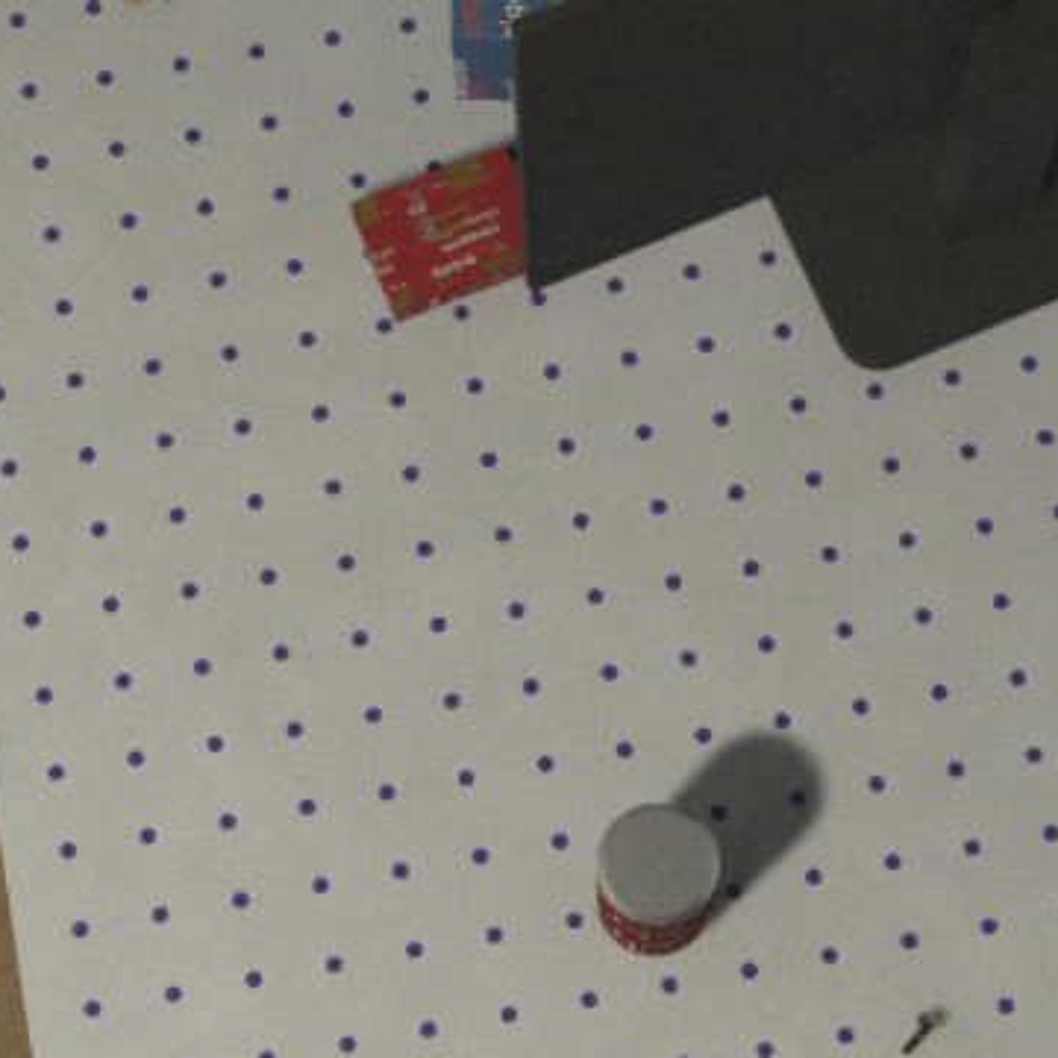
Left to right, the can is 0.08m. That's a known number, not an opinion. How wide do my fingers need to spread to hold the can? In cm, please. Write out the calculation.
True span = 8.0 cm (your figure)
No estimate is needed, so the answer is 8.0 cm.
